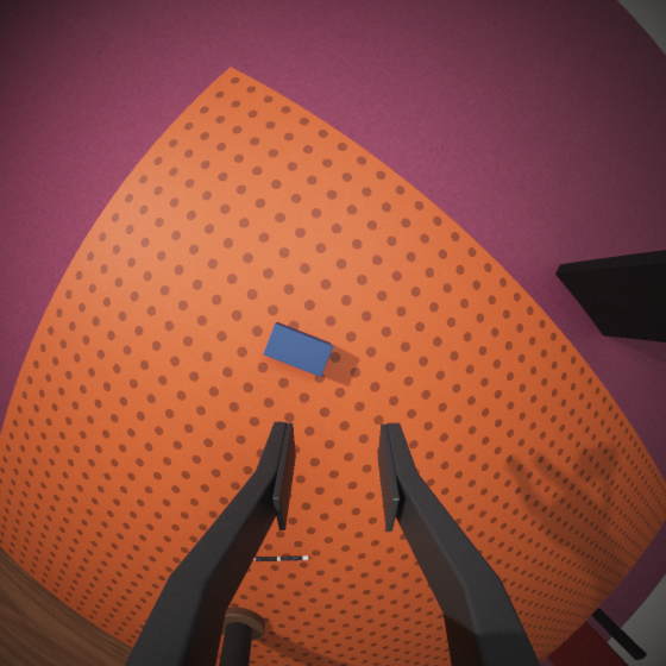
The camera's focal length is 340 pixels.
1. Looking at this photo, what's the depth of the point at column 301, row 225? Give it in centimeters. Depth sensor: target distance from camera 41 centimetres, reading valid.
41
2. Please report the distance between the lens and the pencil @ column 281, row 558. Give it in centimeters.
43.3
